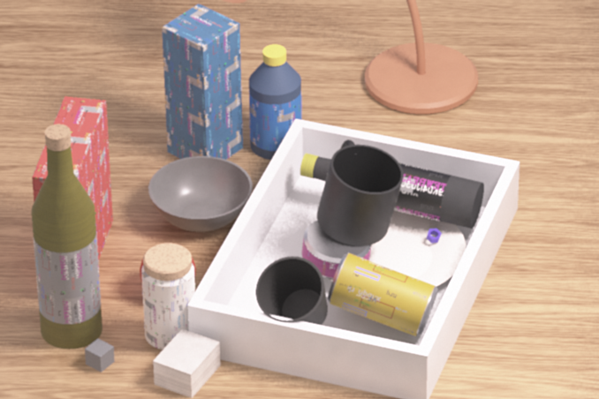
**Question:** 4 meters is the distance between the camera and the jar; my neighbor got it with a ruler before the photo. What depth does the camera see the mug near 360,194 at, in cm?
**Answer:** 408 cm

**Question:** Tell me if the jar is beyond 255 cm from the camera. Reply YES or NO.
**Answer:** YES

